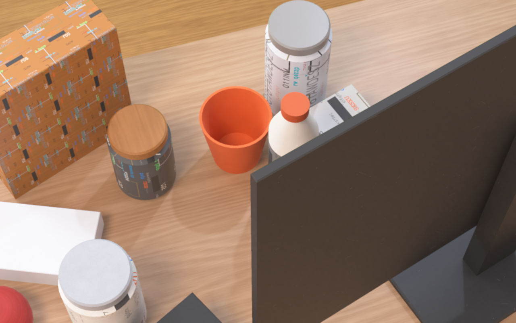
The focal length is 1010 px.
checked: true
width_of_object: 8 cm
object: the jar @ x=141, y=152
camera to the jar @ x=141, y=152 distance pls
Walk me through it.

Actual span = 8.0 cm, as given
Edge pixels: (111, 159), (172, 144)
Span in pixels = √((172 − 111)² + (159 − 144)²) = 63 px
Distance from the camera = focal length × actual span ÷ span in pixels = 1010 × 8.0 ÷ 63 = 128.3 cm
